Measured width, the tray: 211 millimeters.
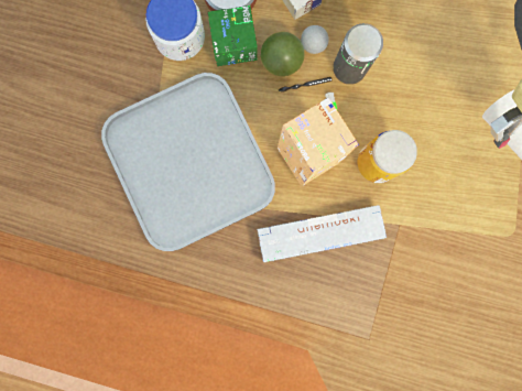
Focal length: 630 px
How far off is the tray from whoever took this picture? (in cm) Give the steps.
Physical span = 21.1 cm (given)
Edges: (125, 191), (250, 132)
Apparent span = √((250 − 125)² + (191 − 132)²) = 138 px
Depth = focal length × physical span ÷ apparent span = 630 × 21.1 ÷ 138 = 96.3 cm
